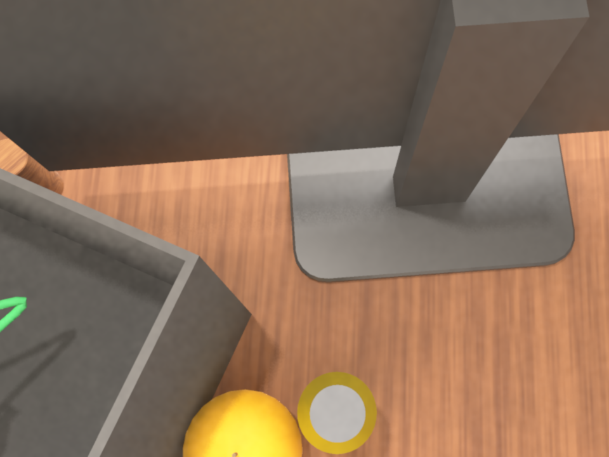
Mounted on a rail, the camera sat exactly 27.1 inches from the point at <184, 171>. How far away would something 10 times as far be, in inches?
271

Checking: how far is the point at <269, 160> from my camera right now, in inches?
27.1

